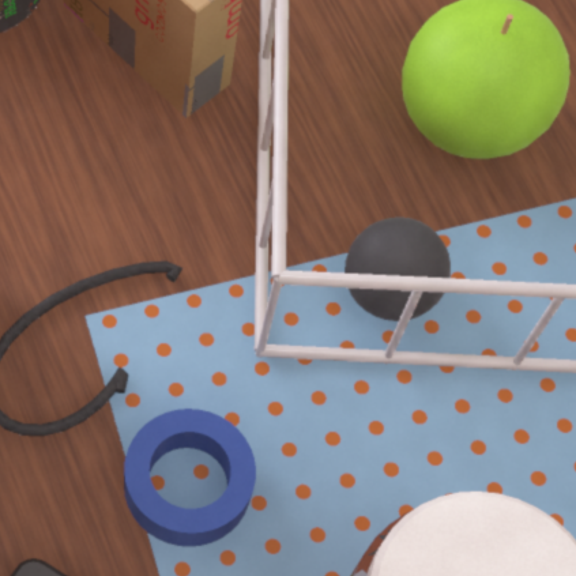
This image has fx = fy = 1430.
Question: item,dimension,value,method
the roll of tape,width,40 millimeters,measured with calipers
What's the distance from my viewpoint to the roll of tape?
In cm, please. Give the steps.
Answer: True size = 4.0 cm, as given
Edge pixels: (124, 477), (255, 477)
Size in pixels = 255 − 124 = 131 px
Distance = focal length × true size / size in pixels = 1430 × 4.0 / 131 = 43.7 cm
